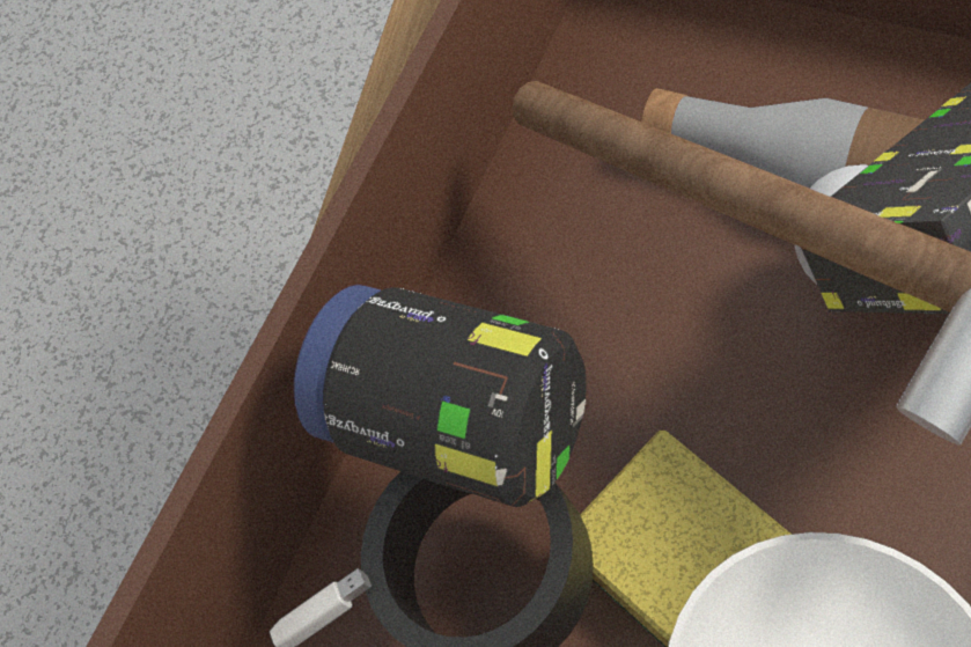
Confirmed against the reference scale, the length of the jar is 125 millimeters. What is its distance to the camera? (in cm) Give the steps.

True span = 12.5 cm (given)
Opposite edges: (301, 350), (579, 430)
Span in pixels = √((579 - 301)² + (430 - 350)²) = 289 px
Focal length ≈ 1480 px
Distance = focal length × true span / span in pixels = 1480 × 12.5 / 289 = 64.0 cm
